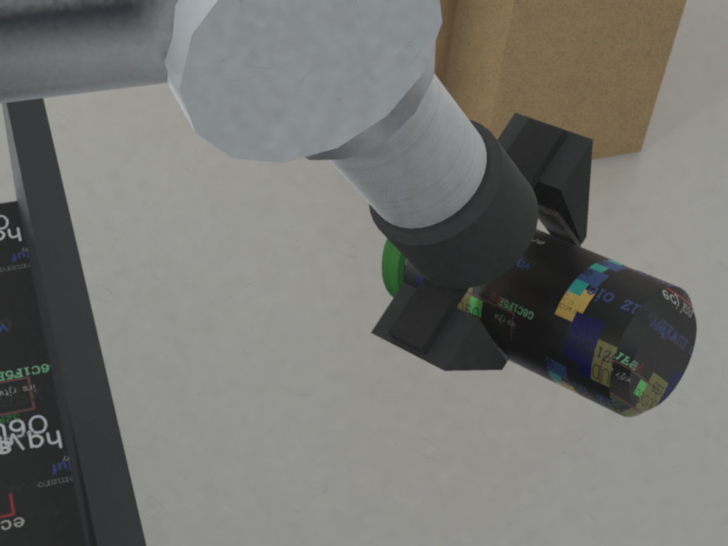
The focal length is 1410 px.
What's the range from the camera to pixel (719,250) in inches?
81.2 inches.

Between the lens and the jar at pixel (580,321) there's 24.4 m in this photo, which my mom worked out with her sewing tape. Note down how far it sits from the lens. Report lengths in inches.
24.4 m can't be right. It looks like about 24.4 inches.

